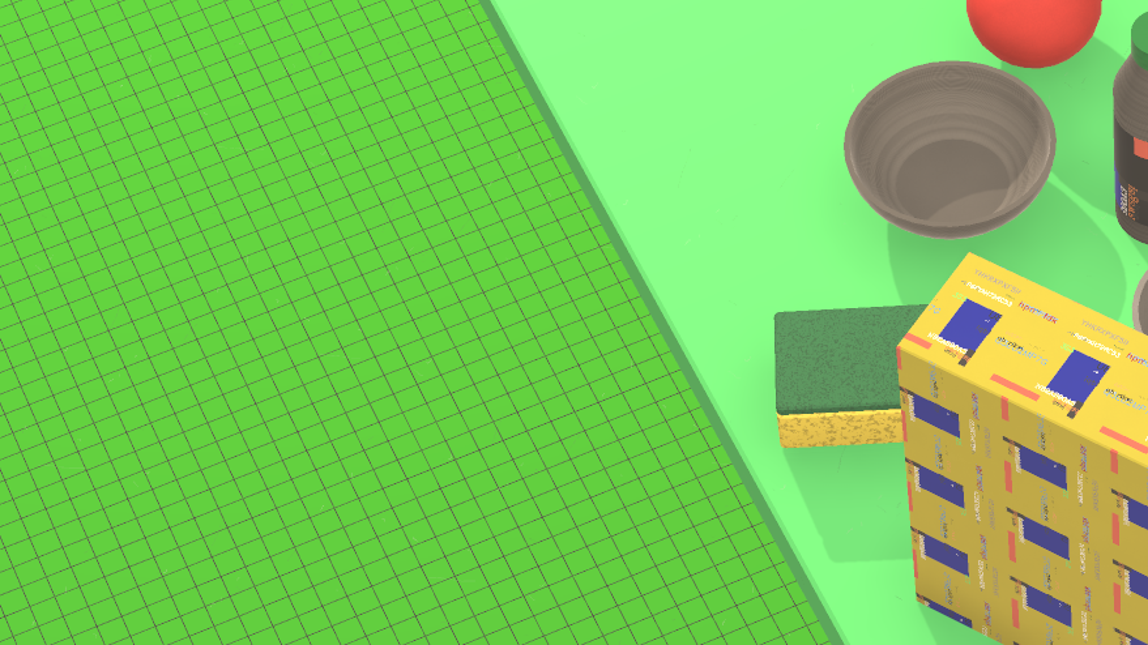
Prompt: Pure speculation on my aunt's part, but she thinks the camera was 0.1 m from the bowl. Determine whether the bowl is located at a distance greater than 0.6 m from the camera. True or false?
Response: true

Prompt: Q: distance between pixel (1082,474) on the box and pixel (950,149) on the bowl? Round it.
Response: approximately 0.4 m

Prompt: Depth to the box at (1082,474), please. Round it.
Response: approximately 2.2 m

